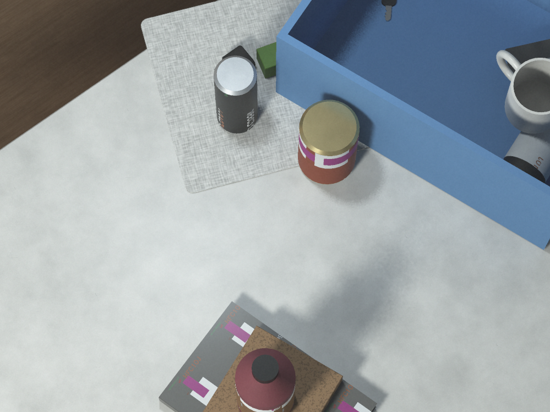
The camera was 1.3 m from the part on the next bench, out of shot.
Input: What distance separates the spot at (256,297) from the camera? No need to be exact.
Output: 2 m
